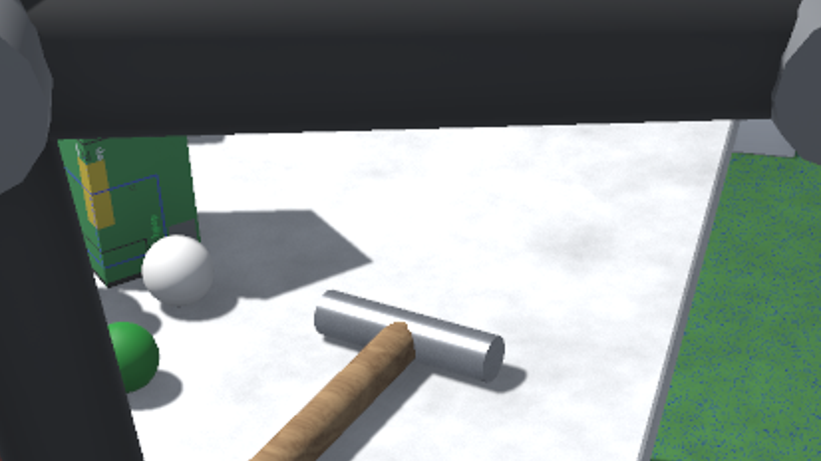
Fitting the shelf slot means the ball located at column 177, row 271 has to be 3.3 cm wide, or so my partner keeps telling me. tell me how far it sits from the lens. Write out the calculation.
Physical size ≈ 4.1 cm
Edge pixels: (148, 285), (210, 254)
Apparent size = √((210 − 148)² + (285 − 254)²) = 69 px
Focal length ≈ 1640 px
Depth = focal length × physical size ÷ apparent size = 1640 × 4.1 ÷ 69 = 97.4 cm
